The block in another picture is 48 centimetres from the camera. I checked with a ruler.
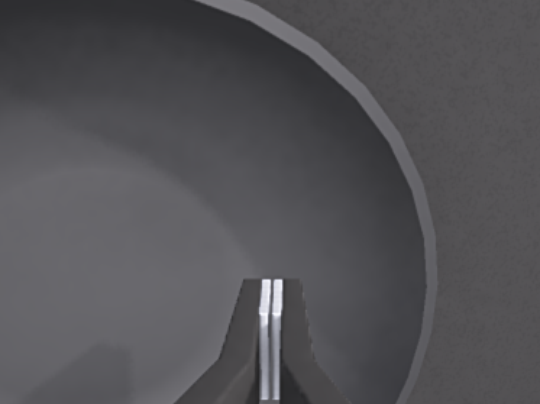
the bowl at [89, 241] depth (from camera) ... 15.3 centimetres
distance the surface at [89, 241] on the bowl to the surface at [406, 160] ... 7.8 centimetres
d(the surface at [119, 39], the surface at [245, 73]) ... 2.6 centimetres
